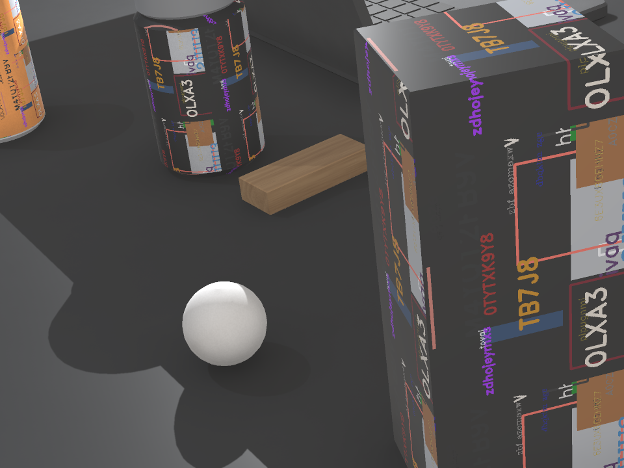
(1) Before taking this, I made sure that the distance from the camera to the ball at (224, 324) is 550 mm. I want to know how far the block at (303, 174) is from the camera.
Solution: Approximately 707 mm.
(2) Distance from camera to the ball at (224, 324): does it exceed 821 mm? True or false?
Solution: False.
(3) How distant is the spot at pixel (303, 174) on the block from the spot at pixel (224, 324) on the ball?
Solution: Approximately 178 mm.
